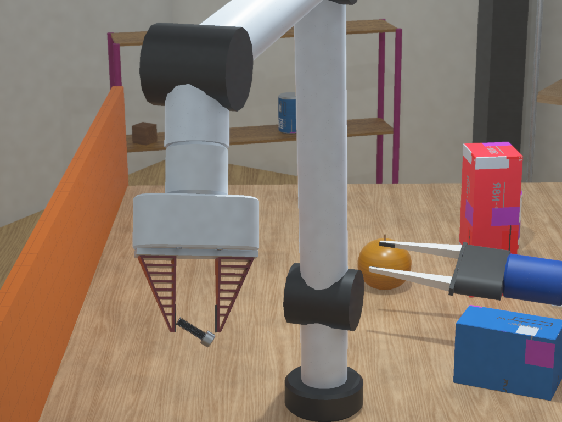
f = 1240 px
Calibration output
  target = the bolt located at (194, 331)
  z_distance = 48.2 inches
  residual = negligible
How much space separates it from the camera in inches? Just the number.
48.2
